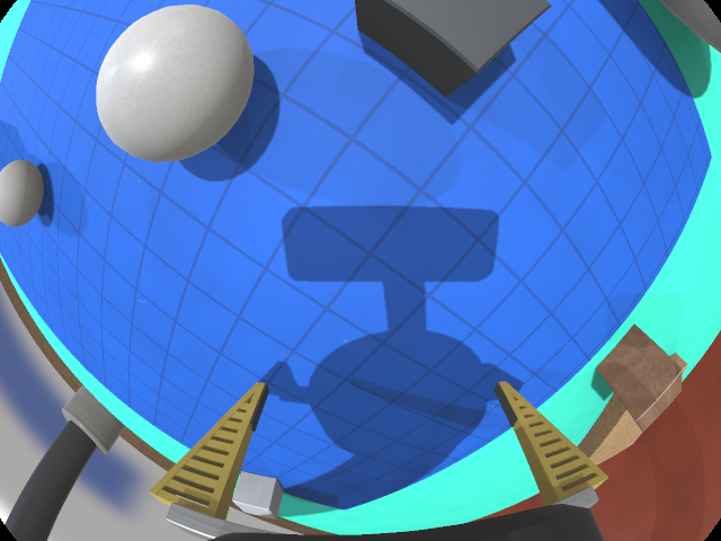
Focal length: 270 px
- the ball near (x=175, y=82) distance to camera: 0.04 m
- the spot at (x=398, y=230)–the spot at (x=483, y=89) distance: 0.06 m
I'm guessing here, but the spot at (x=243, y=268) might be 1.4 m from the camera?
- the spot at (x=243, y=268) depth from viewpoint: 0.1 m
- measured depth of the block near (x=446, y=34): 0.04 m
